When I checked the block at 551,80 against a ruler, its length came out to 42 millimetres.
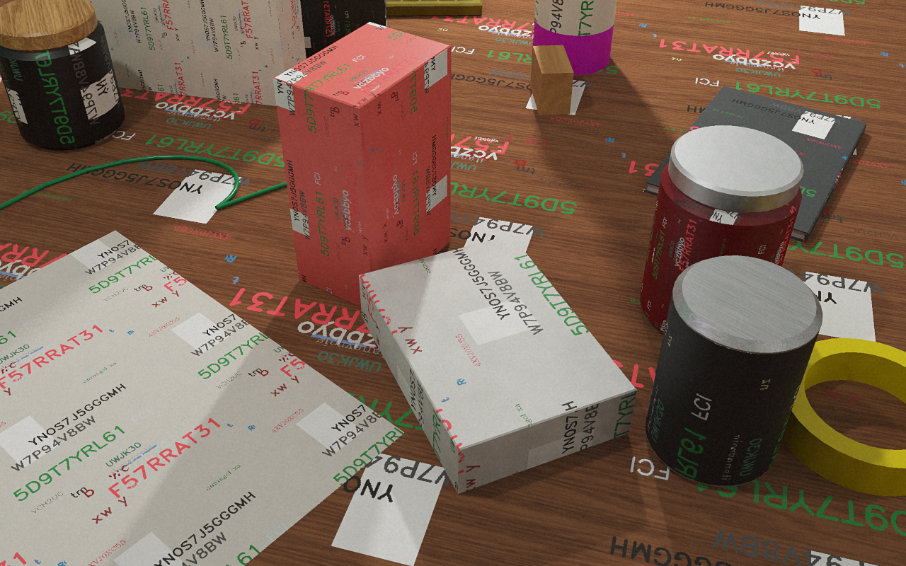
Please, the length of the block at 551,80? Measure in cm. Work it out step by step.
True size ≈ 4.2 cm (as stated)
Answer: 4.2 cm
